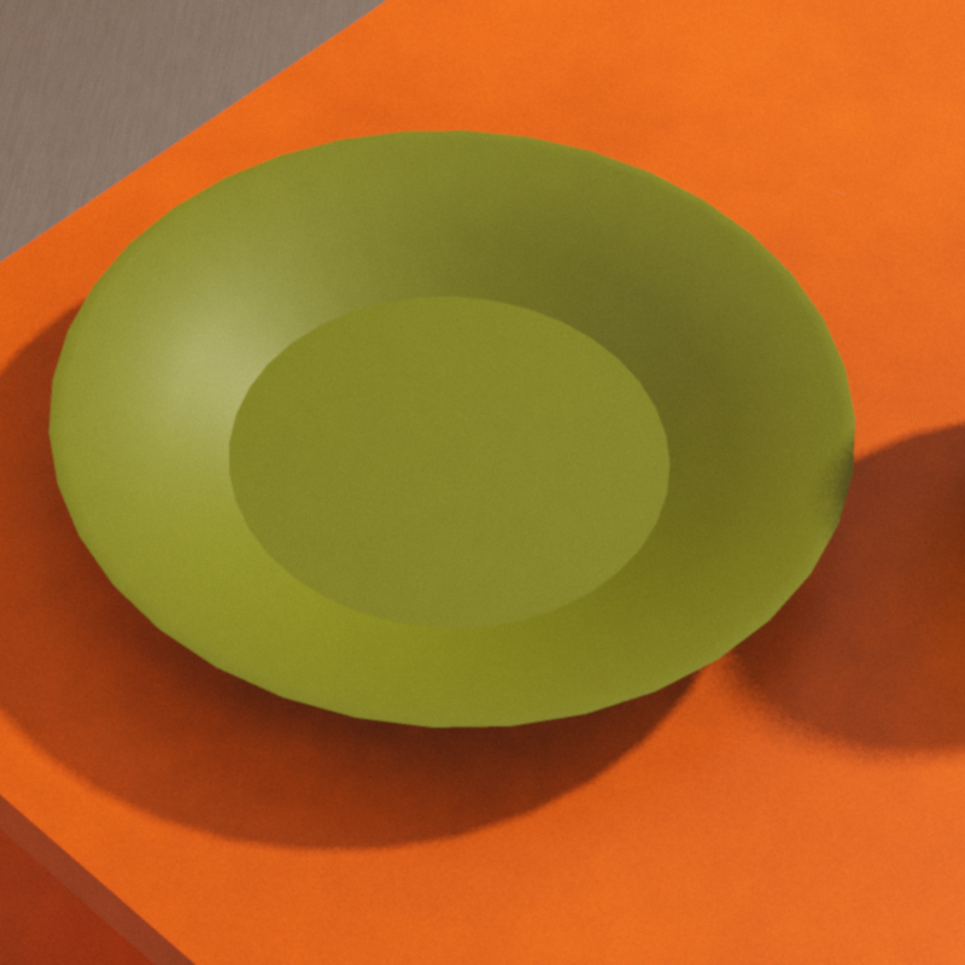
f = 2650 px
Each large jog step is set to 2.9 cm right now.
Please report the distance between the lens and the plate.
53.4 cm.
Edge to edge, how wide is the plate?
15.6 cm.
